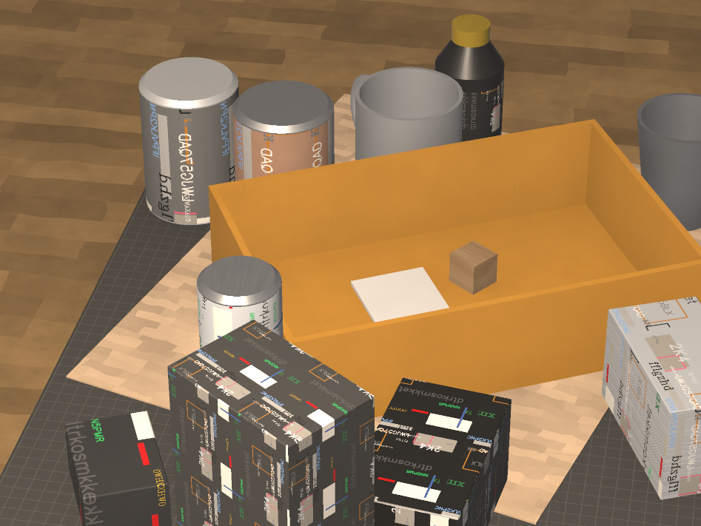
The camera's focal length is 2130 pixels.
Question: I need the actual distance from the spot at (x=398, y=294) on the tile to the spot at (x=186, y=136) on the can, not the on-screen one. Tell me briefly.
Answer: Close to 0.2 m.

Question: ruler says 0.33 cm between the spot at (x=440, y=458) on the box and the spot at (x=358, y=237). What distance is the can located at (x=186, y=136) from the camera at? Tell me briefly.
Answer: Roughly 1.56 m from the viewpoint.

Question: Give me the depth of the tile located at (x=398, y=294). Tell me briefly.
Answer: Close to 1.53 m.

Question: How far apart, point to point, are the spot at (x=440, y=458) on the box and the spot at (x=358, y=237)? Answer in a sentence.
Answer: Roughly 0.33 m. The 0.33 cm figure must have the wrong number or unit.

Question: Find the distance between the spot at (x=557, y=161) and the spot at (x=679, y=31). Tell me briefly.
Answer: Looks like 1.66 m.

